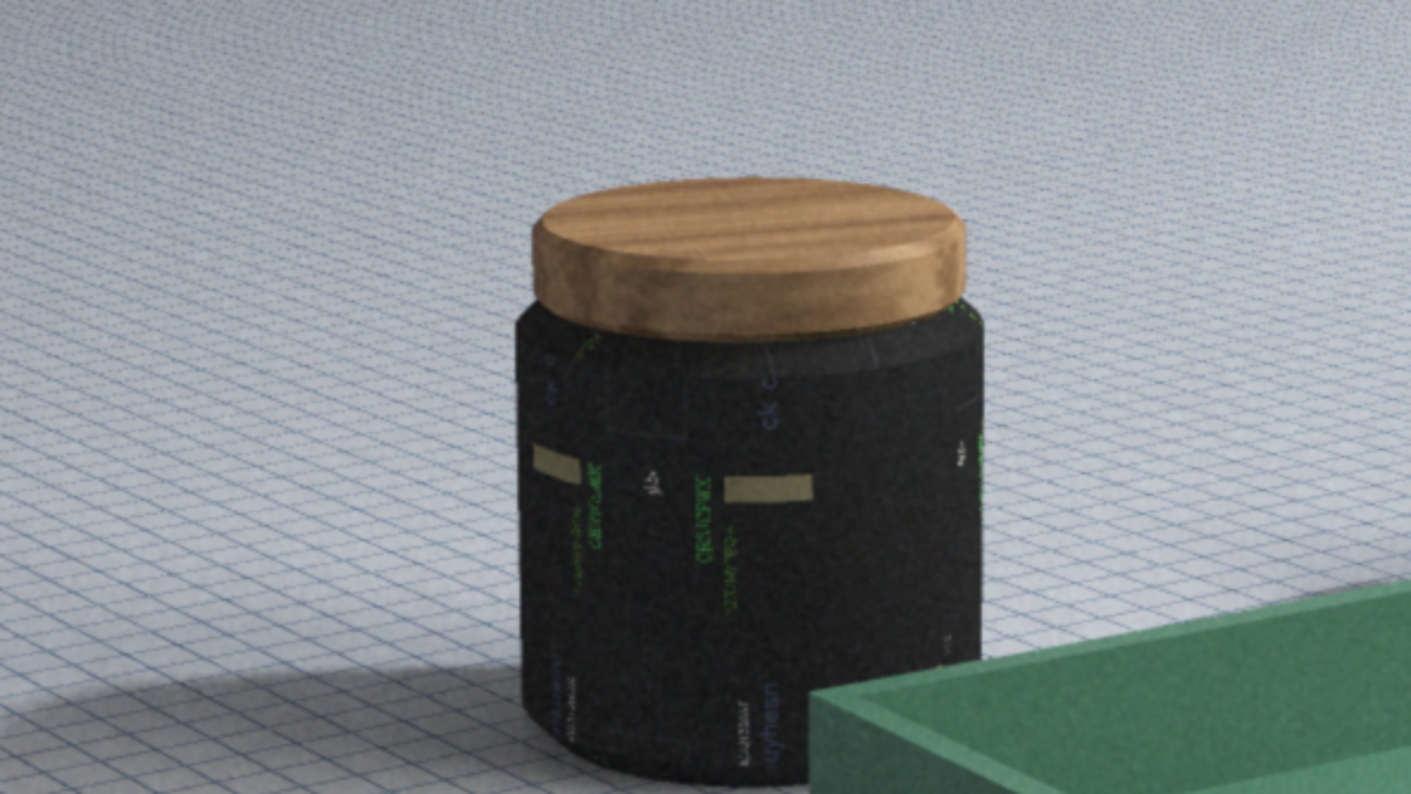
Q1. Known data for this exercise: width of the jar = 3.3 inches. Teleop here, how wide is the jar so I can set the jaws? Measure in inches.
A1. 3.3

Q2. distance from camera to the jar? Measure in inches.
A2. 31.7

